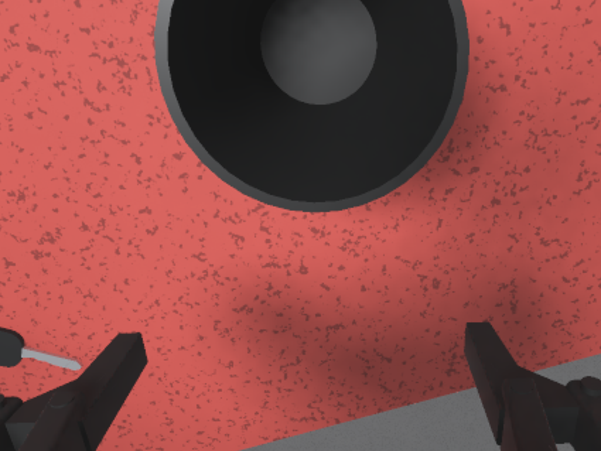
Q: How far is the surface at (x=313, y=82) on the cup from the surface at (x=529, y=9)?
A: That's roughly 94 mm.
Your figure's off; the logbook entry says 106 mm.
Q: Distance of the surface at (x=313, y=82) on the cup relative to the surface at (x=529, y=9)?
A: I get 106 mm.
